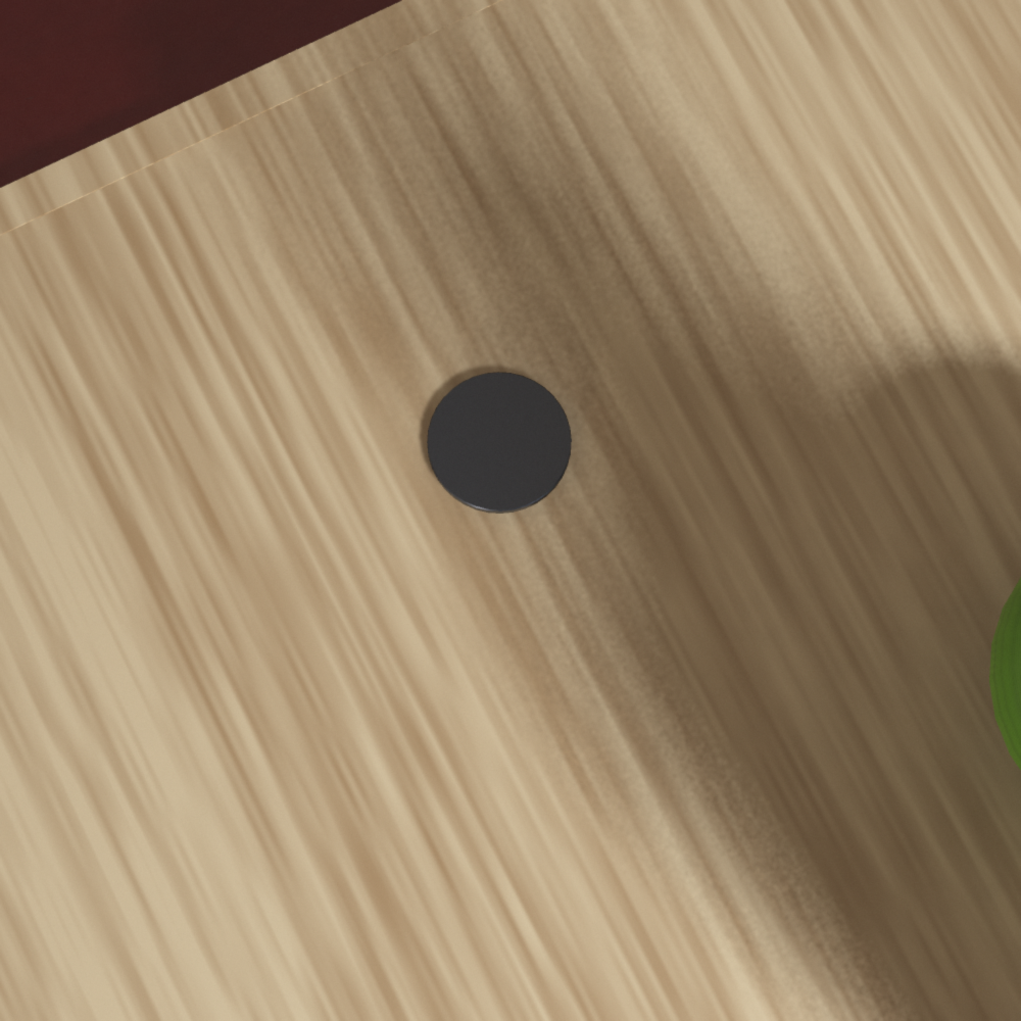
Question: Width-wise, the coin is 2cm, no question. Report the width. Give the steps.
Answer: Physical size = 2.0 cm (from the question)
There's nothing to calculate: the width is 2.0 cm.
